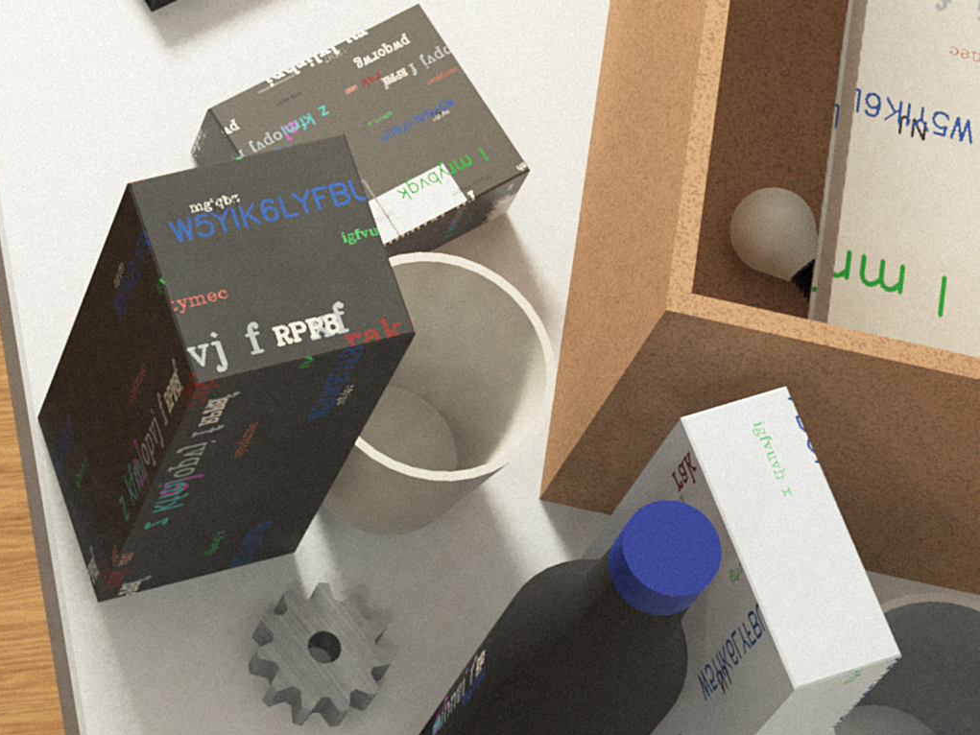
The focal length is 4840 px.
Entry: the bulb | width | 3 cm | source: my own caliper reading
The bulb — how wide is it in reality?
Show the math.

True size = 3.0 cm (from the question)
There's nothing to calculate: the width is 3.0 cm.
